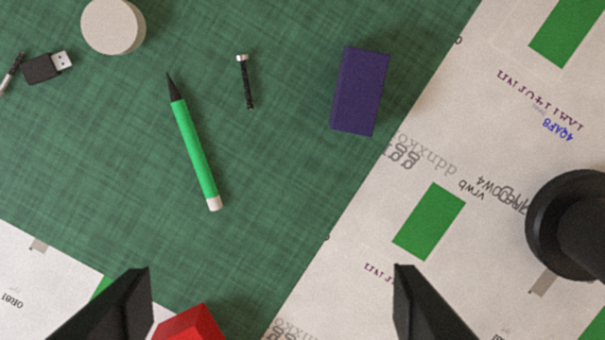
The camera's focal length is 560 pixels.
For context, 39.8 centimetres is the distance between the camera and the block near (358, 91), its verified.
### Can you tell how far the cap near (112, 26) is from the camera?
It's 40.1 centimetres away.

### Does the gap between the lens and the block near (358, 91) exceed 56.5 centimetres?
No.

